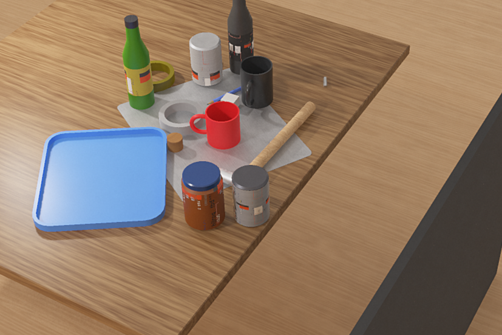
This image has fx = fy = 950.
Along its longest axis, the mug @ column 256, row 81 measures 0.4 ft.
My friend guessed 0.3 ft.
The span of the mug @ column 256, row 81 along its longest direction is 0.4 ft.
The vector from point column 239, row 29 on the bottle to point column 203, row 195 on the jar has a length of 1.7 ft.
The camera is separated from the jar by 6 ft.
